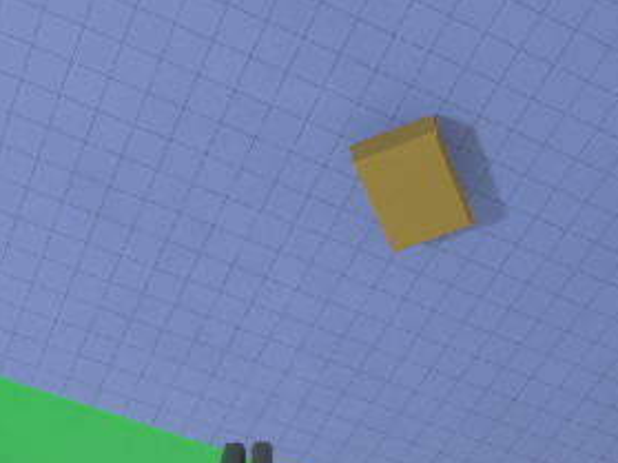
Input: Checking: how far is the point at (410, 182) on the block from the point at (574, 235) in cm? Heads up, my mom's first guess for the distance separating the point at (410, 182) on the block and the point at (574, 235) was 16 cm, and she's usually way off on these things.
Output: 8
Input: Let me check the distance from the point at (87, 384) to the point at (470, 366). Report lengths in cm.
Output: 17
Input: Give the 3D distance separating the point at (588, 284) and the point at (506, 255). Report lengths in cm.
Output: 4
